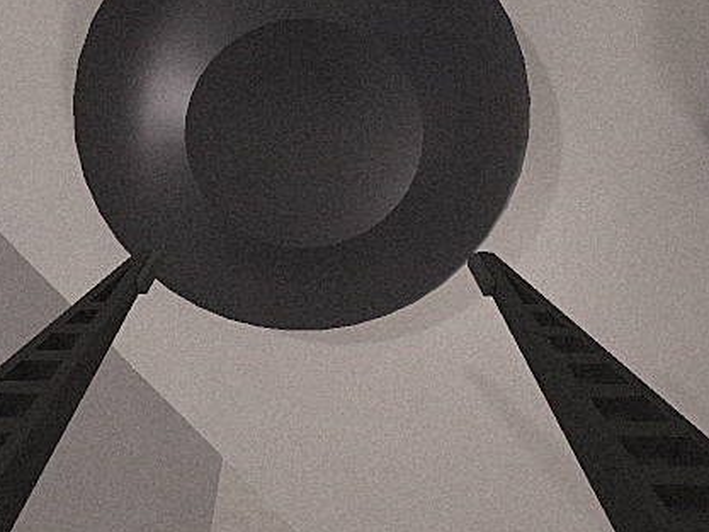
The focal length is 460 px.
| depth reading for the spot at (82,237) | 9 inches |
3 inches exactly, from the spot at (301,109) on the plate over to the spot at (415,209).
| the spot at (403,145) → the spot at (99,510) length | 28 inches |
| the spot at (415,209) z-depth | 9 inches |
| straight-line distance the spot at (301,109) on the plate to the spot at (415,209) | 3 inches |
